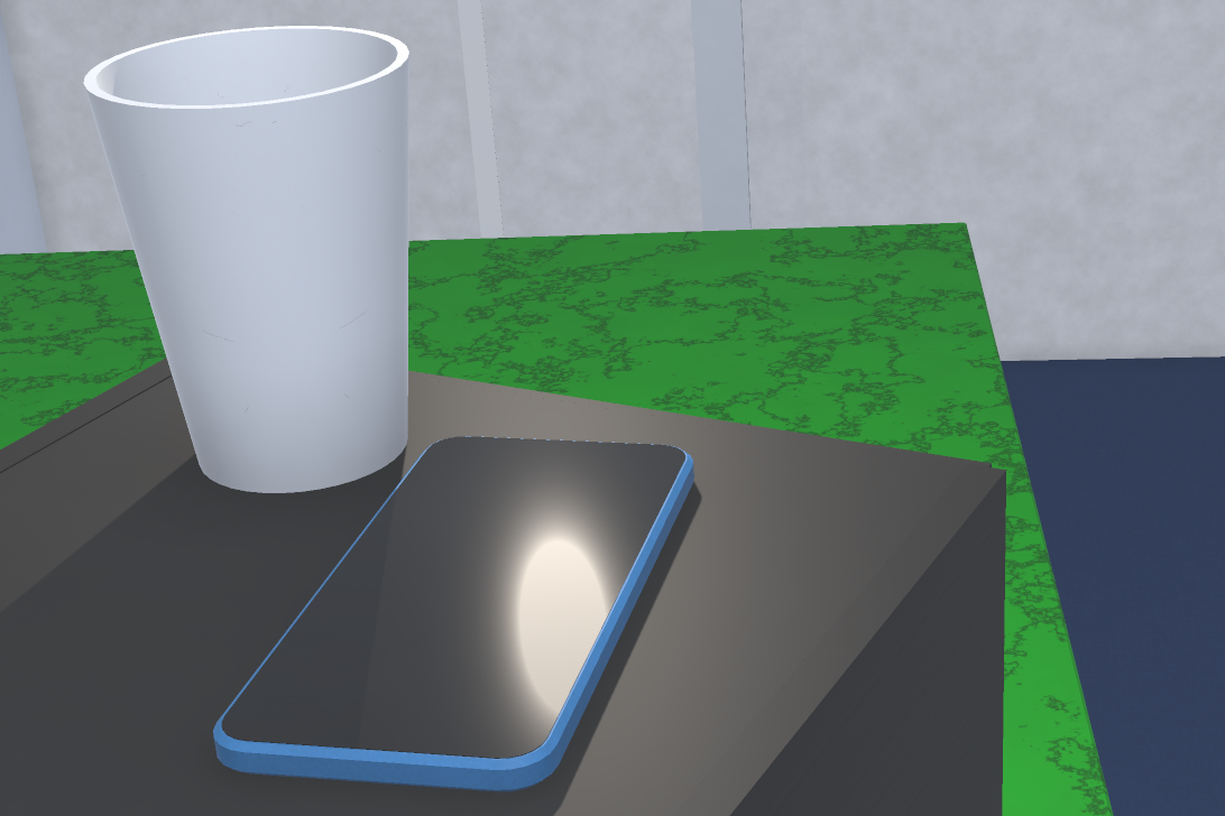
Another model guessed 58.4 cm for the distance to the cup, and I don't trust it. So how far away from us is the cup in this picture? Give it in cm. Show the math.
Actual span ≈ 7.0 cm
Opposite edges: (137, 259), (407, 259)
Apparent span = 407 - 137 = 270 px
Focal length ≈ 2090 px
Distance = focal length × actual span / apparent span = 2090 × 7.0 / 270 = 54.2 cm
